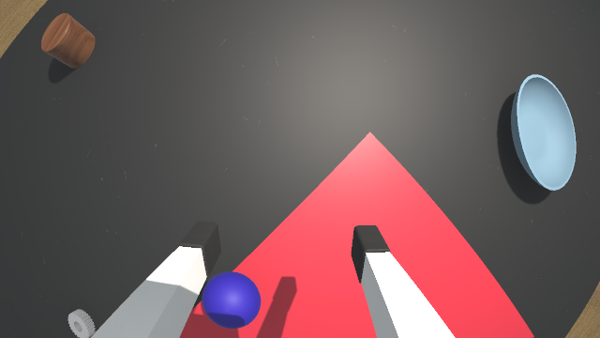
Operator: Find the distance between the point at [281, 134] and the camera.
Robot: The z-distance from the camera to the point at [281, 134] is 20.3 cm.
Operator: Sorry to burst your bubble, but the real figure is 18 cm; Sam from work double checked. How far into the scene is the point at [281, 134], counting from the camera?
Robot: Relative to the camera, the point at [281, 134] sits at a depth of 18 cm.
